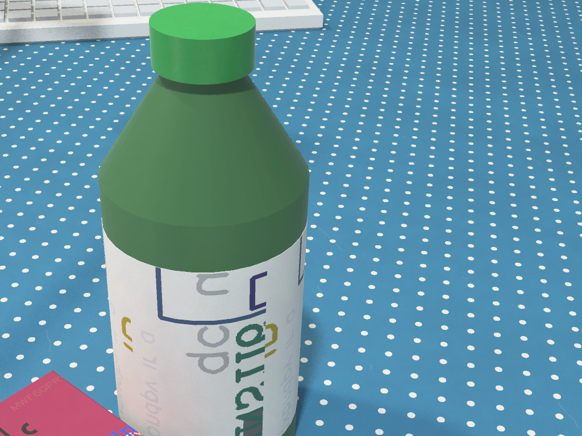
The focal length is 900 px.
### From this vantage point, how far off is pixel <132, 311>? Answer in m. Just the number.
0.28

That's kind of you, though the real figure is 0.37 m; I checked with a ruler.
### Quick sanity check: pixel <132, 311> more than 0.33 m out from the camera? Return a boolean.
True

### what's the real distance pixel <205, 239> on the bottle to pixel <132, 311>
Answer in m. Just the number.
0.05

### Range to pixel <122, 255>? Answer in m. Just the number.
0.36

